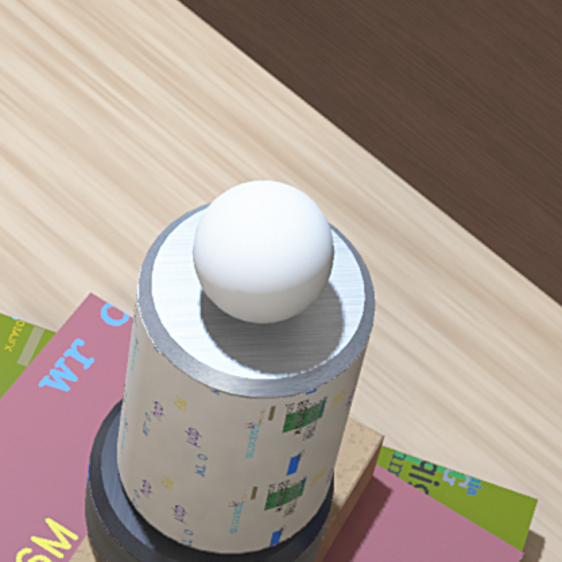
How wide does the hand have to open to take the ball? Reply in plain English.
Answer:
The true width of the ball is 4.2 cm.
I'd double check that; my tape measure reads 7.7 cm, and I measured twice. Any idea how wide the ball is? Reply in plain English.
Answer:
The true width of the ball is 7.7 cm.
